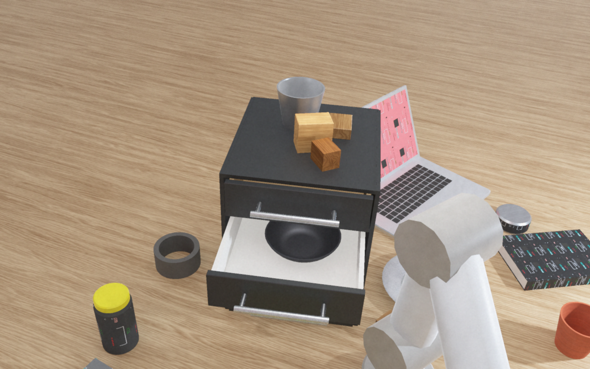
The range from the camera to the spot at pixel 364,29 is 246cm.
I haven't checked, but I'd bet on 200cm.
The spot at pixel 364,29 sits 246cm from the camera.
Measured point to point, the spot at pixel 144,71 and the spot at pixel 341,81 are 72cm apart.
